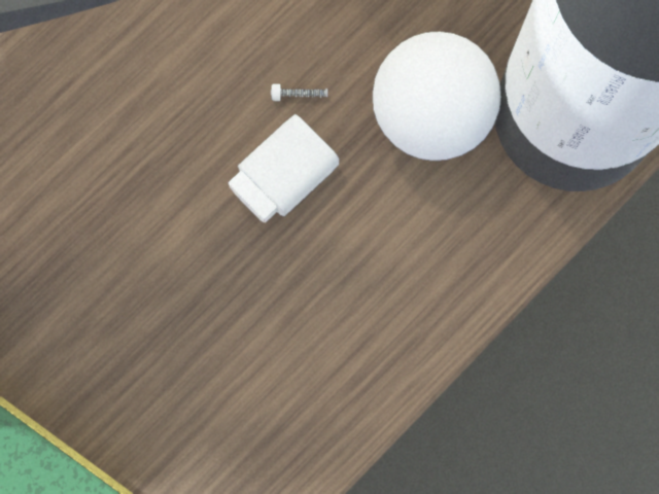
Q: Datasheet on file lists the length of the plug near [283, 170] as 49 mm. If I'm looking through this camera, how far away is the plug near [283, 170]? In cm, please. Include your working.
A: True span = 4.9 cm, as given
Opposite edges: (246, 204), (318, 137)
Apparent span = sqrt((318 - 246)^2 + (204 - 137)^2) = 98 px
Focal length: about 1130 px
Depth = focal length * true span / apparent span = 1130 * 4.9 / 98 = 56.5 cm
